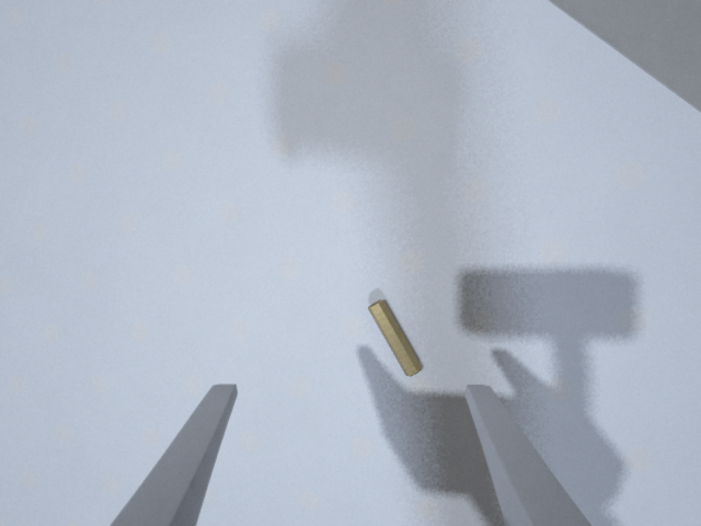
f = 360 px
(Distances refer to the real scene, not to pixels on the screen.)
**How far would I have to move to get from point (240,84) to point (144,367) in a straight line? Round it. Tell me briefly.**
approx 7 in

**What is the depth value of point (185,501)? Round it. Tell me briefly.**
3 in from the camera.

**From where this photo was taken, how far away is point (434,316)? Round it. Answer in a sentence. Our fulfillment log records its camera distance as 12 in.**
It's 12 in, as stated.

